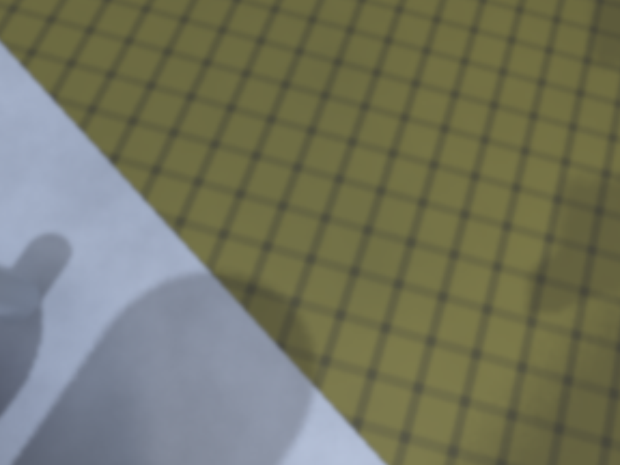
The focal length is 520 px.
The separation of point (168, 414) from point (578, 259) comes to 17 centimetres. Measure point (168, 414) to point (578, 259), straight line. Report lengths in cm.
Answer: 17 centimetres
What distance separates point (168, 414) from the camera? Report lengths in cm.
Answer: 20.3 centimetres
